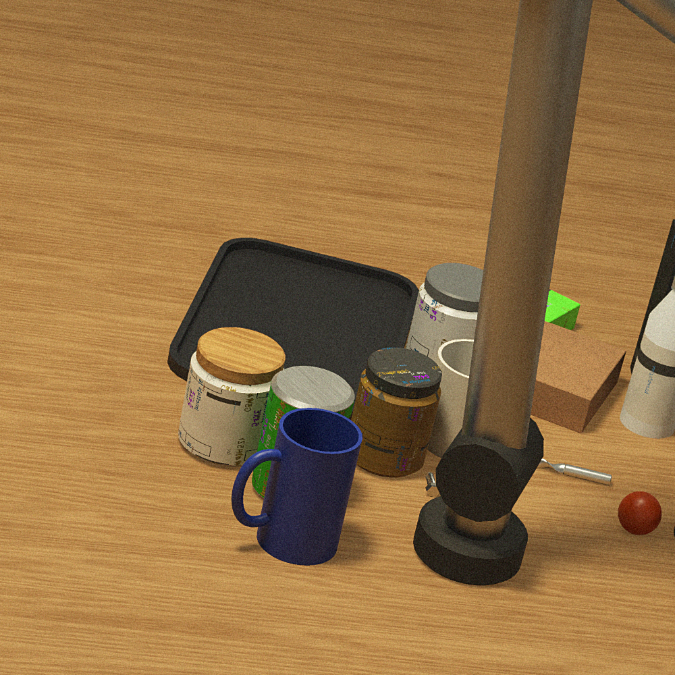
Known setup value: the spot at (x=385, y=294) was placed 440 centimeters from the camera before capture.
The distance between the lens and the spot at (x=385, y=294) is 440 centimeters.
